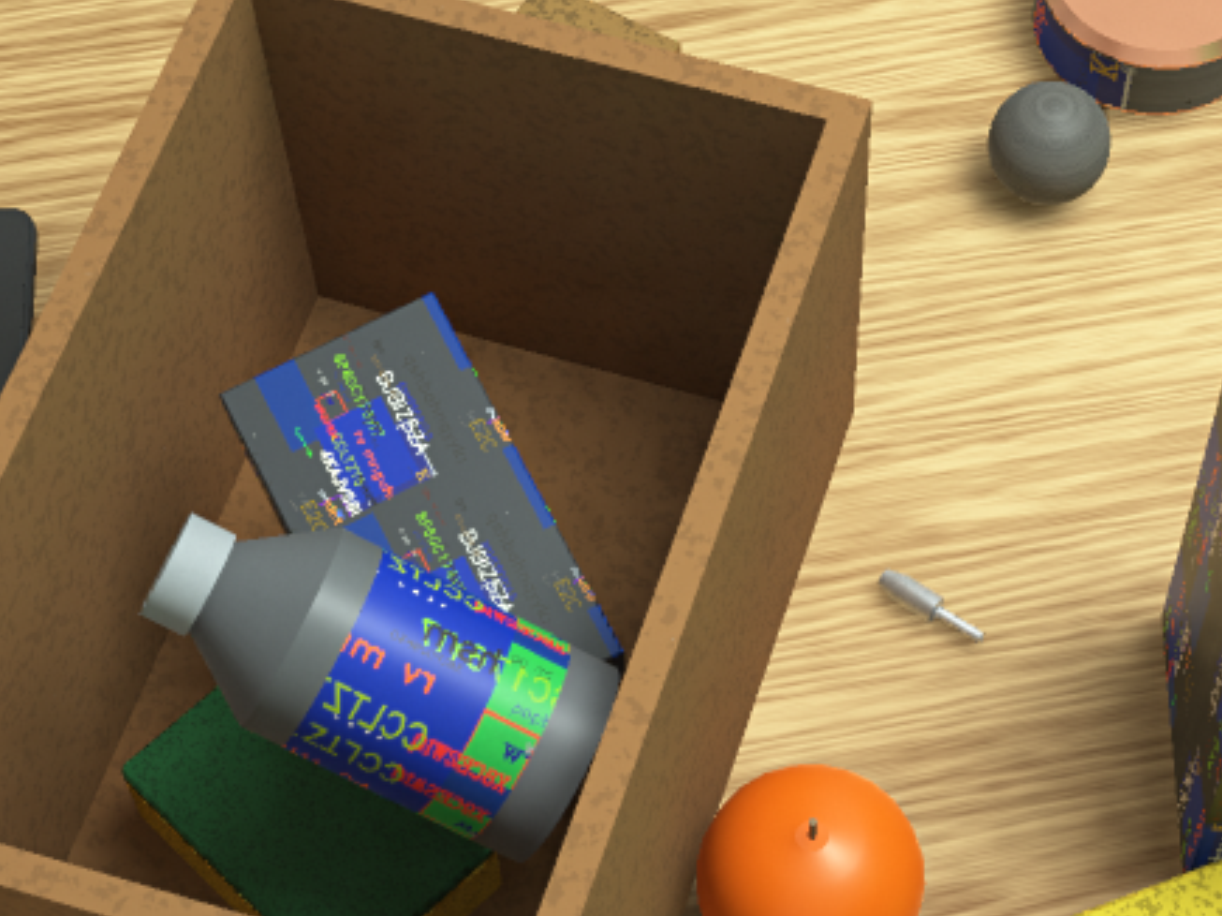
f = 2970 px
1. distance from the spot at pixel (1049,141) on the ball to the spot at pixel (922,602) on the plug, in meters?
0.172 m
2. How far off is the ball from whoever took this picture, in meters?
1.013 m
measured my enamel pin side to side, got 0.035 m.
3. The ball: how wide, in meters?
0.041 m
